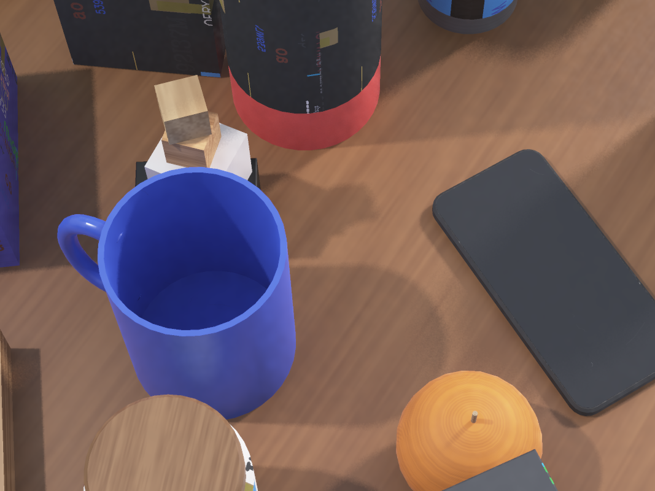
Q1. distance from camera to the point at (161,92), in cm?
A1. 71 centimetres

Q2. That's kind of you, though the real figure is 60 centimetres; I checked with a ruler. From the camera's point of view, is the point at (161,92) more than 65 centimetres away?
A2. no

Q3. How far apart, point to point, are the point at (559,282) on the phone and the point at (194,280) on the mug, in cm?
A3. 17 centimetres

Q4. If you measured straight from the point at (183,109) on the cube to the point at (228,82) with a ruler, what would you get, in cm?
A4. 13 centimetres

